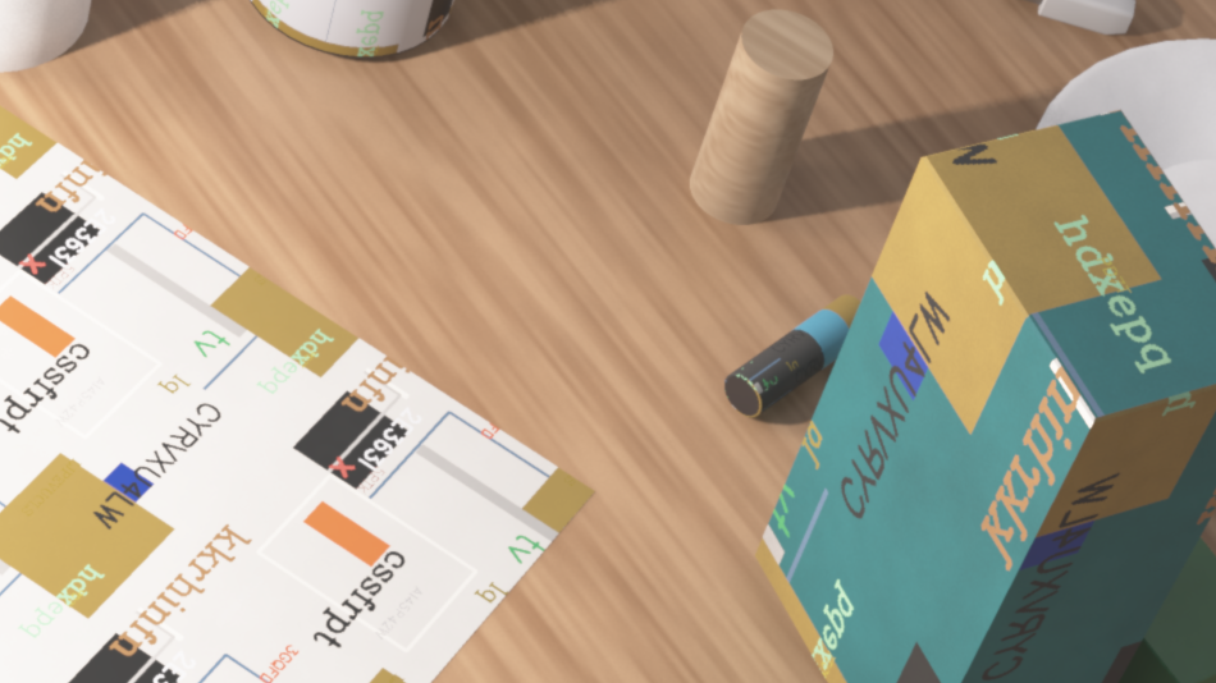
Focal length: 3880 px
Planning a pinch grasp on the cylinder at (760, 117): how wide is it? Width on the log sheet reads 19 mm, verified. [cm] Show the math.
Actual size: about 1.9 cm (from the question)
There's nothing to calculate: the width is 1.9 cm.
